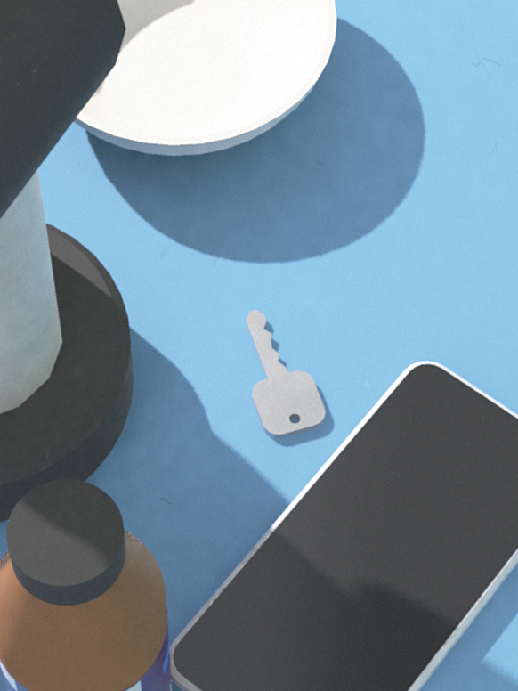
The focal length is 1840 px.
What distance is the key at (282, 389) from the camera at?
659 millimetres
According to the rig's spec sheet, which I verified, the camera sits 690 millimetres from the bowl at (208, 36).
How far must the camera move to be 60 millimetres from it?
630 millimetres
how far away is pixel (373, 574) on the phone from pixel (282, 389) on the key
74 millimetres
